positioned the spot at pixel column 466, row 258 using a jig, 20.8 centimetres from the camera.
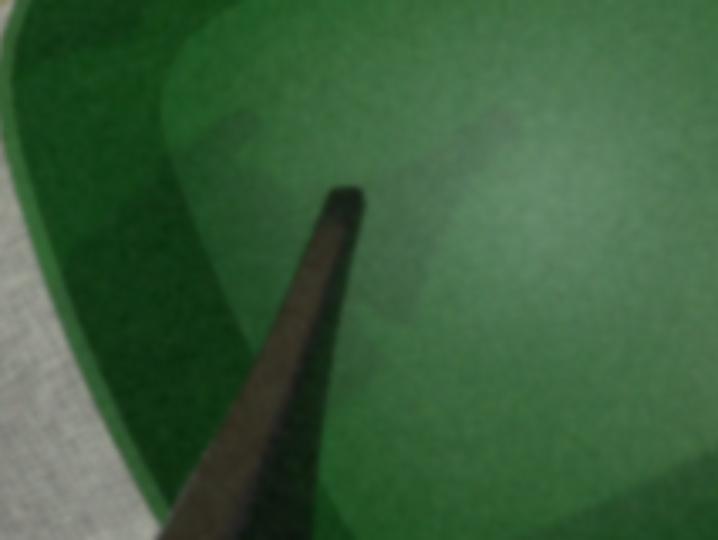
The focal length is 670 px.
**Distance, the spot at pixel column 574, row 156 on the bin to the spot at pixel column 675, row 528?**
13.2 centimetres

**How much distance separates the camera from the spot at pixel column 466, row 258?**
20.8 centimetres

